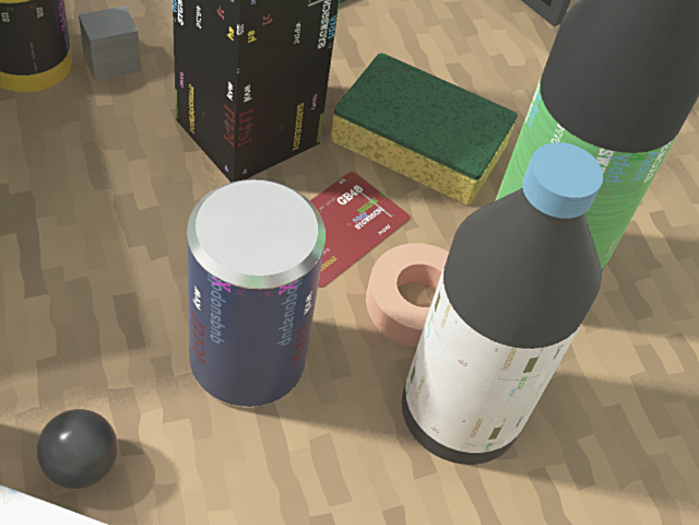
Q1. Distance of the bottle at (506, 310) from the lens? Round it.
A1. 42 cm

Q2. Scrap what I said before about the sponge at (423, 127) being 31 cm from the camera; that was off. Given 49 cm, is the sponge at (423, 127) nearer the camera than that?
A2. no

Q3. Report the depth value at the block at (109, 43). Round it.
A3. 66 cm

